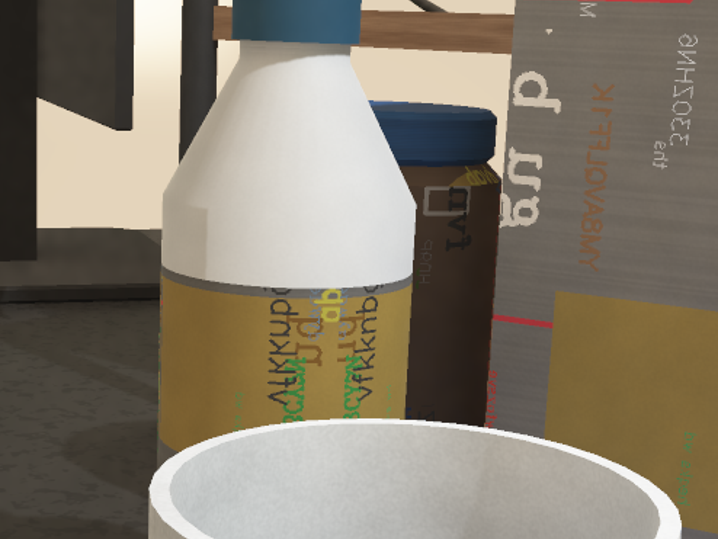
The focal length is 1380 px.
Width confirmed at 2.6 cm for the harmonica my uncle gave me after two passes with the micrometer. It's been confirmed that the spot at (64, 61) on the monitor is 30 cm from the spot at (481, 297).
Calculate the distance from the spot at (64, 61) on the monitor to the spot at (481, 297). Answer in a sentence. Going straight from the spot at (64, 61) on the monitor to the spot at (481, 297) covers 30 cm.
